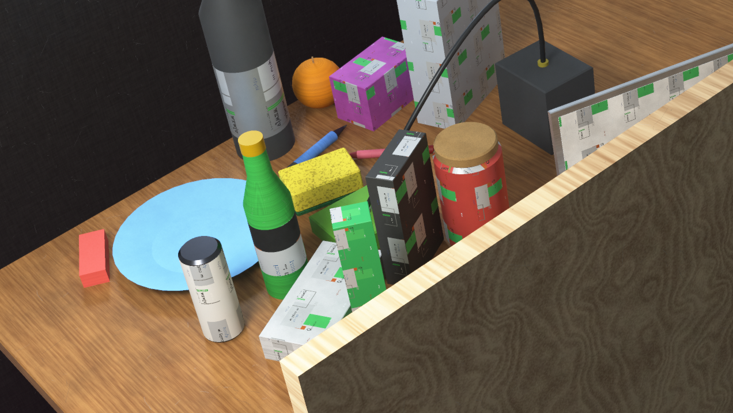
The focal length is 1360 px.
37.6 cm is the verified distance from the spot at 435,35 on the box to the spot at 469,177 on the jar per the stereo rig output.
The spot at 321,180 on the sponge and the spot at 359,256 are 41.9 cm apart.
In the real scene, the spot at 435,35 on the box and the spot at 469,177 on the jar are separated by 37.6 cm, point to point.
